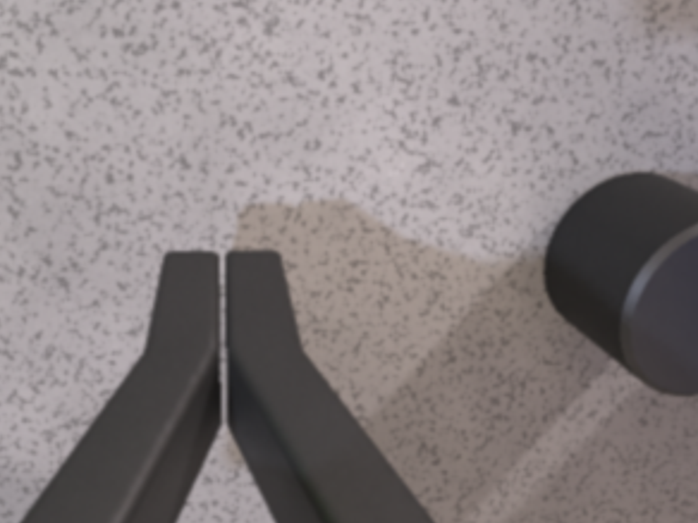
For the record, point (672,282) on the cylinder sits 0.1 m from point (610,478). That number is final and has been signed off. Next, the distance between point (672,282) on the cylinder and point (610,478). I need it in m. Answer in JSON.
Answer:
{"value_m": 0.1}
